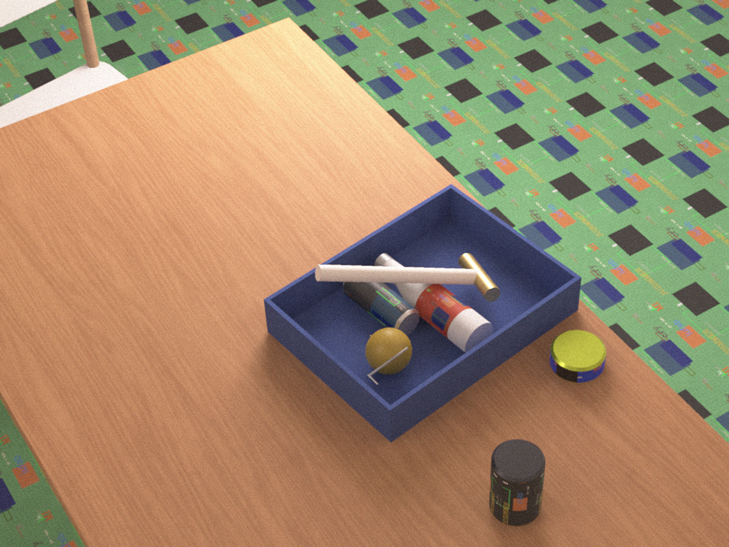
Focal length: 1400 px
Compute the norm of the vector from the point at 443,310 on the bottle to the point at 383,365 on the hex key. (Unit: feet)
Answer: 0.5 feet
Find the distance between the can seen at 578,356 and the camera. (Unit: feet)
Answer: 7 feet
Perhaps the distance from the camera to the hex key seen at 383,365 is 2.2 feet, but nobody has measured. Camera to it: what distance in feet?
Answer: 6.9 feet
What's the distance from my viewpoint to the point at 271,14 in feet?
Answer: 13.4 feet
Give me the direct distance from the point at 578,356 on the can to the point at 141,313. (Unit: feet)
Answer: 2.3 feet
